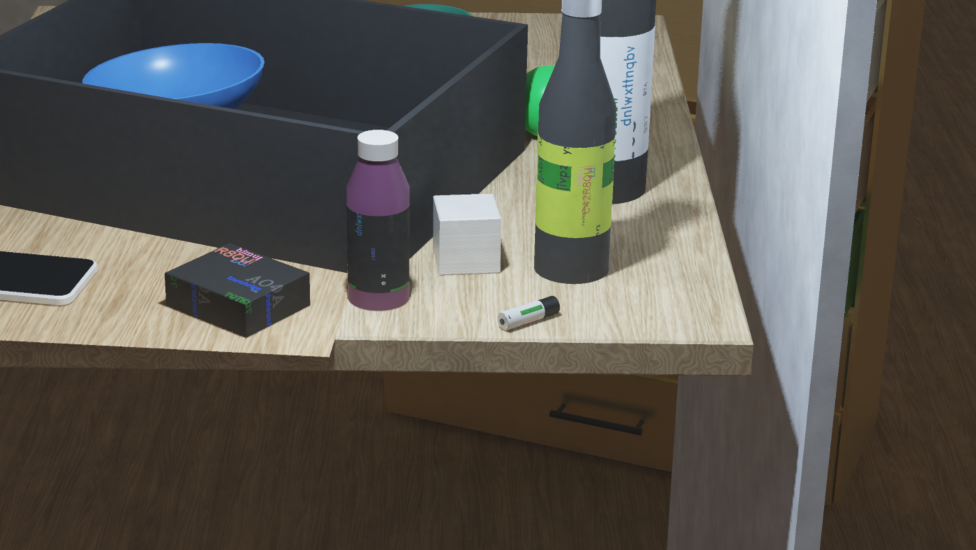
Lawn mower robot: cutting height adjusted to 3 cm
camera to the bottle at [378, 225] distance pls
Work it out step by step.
True size ≈ 4.7 cm
Endpoints: (346, 220), (409, 220)
Apparent size = 409 − 346 = 63 px
Focal length ≈ 2040 px
Depth = focal length × true size ÷ apparent size = 2040 × 4.7 ÷ 63 = 152.2 cm
